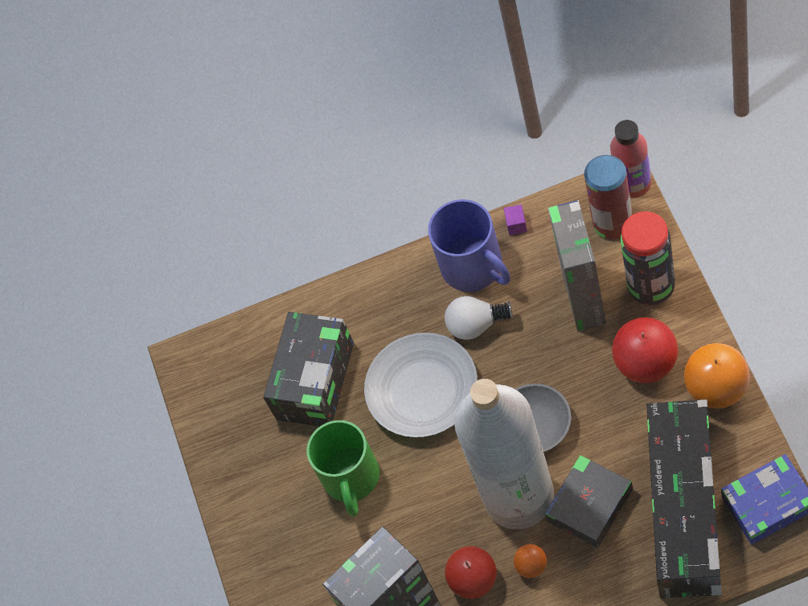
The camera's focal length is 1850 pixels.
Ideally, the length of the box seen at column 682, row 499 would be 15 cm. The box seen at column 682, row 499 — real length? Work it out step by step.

Depth ≈ 219.8 cm
Edges: (675, 401), (689, 596)
Span in pixels = sqrt((689 - 675)^2 + (596 - 401)^2) = 196 px
True span = depth * span in pixels / focal length = 219.8 * 196 / 1850 = 23.3 cm
